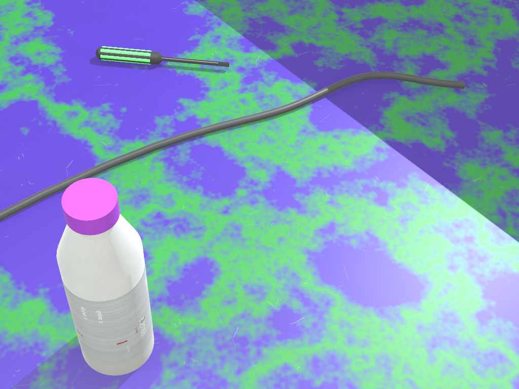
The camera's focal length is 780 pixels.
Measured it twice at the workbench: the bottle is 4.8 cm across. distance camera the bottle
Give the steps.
True size = 4.8 cm (given)
Edge pixels: (64, 286), (145, 265)
Size in pixels = √((145 - 64)² + (286 - 265)²) = 84 px
Depth = focal length · true size / size in pixels = 780 · 4.8 / 84 = 44.6 cm
